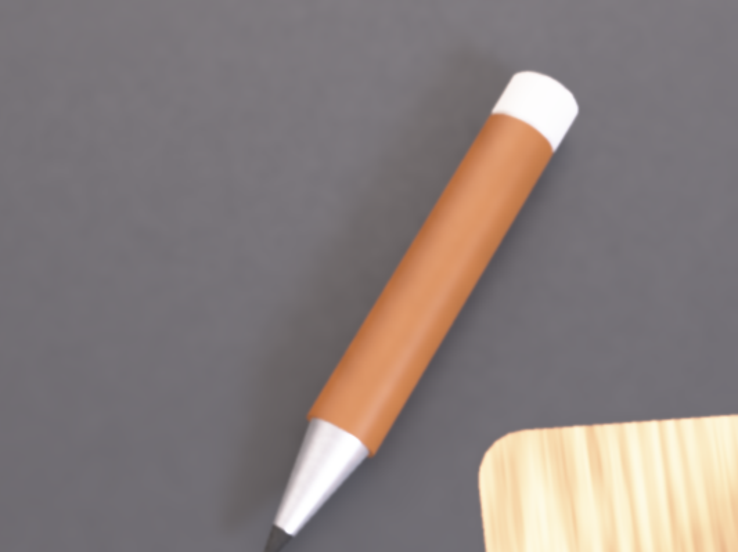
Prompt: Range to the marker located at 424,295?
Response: 357 mm.

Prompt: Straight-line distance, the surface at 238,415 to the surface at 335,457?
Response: 29 mm.

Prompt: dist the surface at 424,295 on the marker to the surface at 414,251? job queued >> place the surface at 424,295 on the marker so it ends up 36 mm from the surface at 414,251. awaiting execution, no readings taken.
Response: 12 mm.

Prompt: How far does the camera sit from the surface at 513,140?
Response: 369 mm.

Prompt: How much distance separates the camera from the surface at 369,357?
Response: 352 mm.

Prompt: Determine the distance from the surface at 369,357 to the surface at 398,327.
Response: 10 mm.

